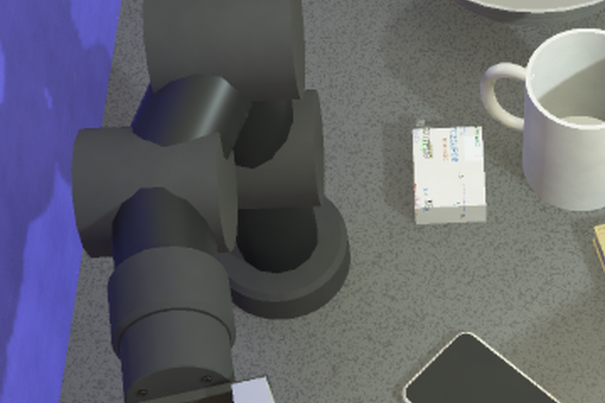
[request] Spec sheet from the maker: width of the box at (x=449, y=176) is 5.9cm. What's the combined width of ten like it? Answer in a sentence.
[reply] It works out to 59cm.
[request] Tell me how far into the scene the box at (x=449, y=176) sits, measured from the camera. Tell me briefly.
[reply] Depth: 125.8cm.
